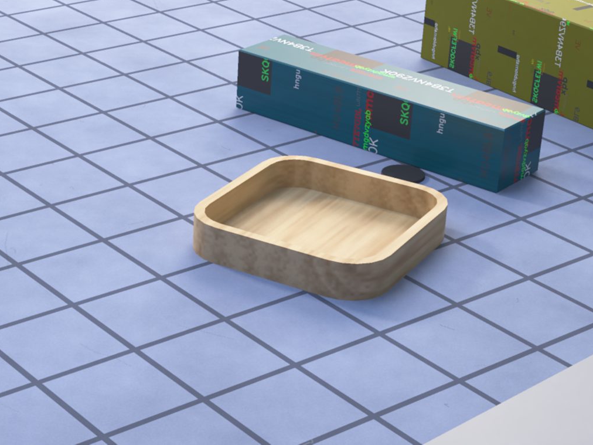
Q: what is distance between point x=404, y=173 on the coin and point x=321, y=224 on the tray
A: 0.089 m
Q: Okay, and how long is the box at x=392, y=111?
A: 0.191 m
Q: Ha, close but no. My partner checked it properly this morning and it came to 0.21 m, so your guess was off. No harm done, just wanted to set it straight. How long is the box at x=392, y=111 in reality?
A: 0.21 m
